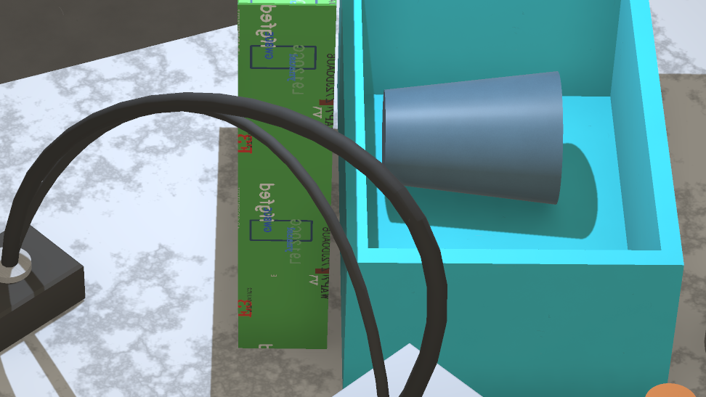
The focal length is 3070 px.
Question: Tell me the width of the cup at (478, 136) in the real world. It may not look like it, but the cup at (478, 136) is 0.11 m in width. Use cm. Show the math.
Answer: Physical size = 11.0 cm, as given
So the width is 11.0 cm.
